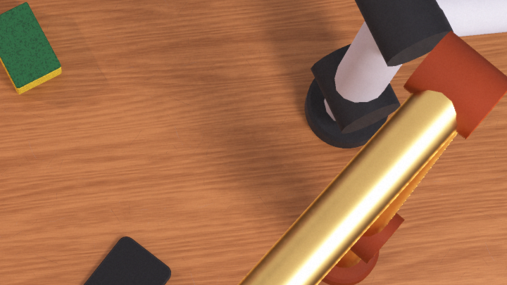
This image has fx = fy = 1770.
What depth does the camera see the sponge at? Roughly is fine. 2.1 m.
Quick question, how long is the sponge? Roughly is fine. Estimated 0.1 m.
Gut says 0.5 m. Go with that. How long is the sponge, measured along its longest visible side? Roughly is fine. Roughly 0.1 m at its longest.
